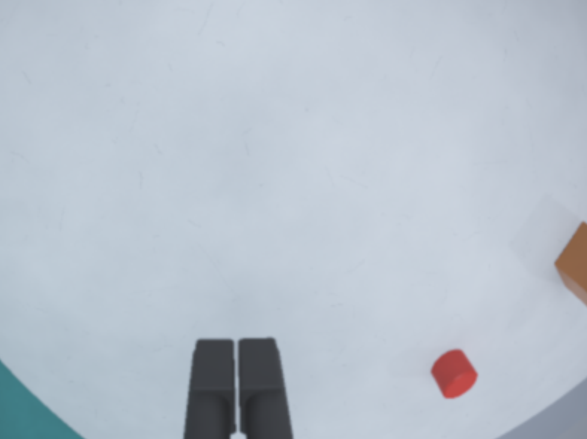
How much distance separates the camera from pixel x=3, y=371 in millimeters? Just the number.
215
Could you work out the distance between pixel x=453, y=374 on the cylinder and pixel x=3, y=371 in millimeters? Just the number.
405
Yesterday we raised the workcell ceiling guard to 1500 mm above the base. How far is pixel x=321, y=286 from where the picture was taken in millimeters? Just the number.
143
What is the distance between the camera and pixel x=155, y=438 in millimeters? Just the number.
177
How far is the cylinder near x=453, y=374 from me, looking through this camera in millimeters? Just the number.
162
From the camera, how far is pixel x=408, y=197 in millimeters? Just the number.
133
